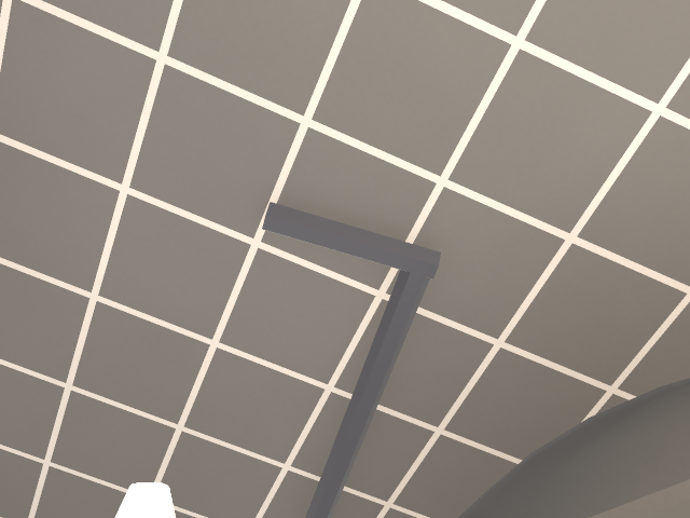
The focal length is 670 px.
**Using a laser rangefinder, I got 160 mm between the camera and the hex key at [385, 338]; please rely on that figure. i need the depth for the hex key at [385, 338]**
160 mm

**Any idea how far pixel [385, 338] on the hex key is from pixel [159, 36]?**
roughly 83 mm

